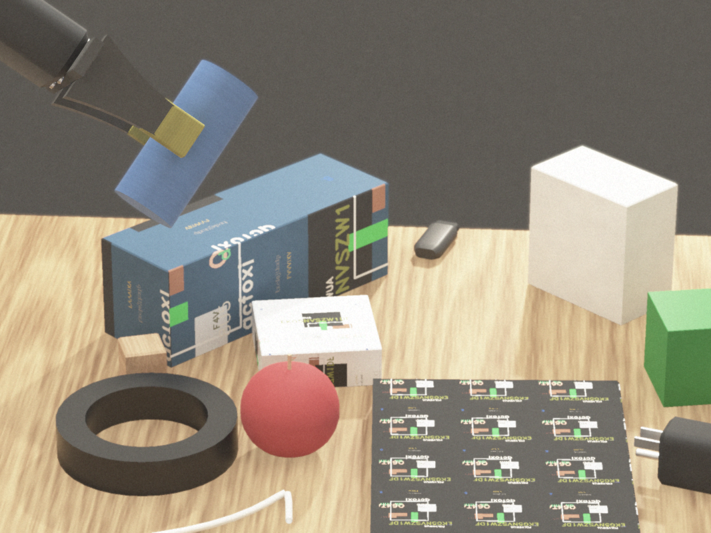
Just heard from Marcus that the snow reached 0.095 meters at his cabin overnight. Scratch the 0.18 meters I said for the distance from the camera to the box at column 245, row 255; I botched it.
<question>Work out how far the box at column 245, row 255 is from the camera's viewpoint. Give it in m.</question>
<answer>About 1.91 meters</answer>
